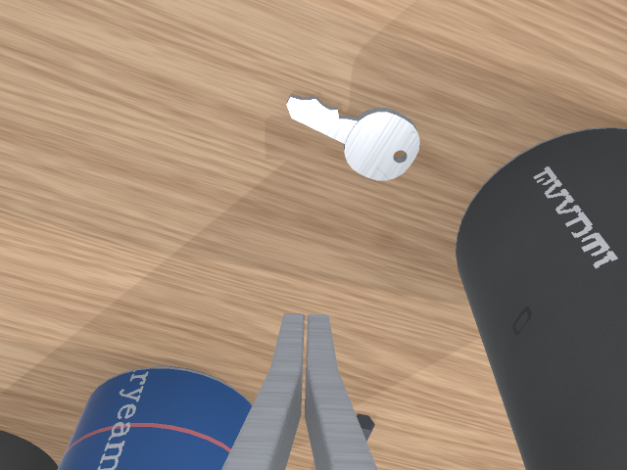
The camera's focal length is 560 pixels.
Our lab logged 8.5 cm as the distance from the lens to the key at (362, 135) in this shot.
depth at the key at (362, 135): 8.5 cm
